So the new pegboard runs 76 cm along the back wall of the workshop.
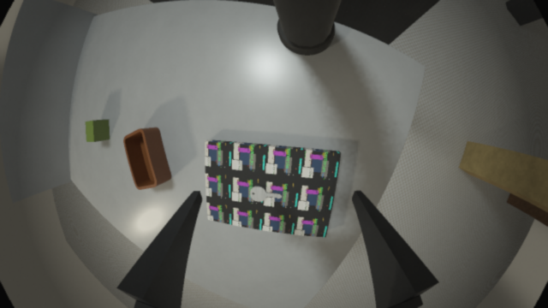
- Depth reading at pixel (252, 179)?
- Roughly 29.1 cm.
